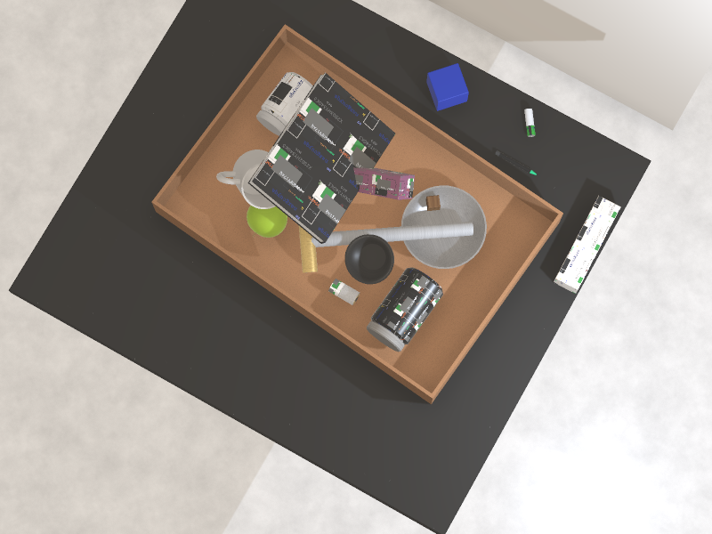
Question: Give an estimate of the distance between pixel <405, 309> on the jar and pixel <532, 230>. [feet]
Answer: 0.9

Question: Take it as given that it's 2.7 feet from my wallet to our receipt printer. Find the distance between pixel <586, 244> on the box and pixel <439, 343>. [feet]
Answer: 1

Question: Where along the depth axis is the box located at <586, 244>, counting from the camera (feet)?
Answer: 11.2

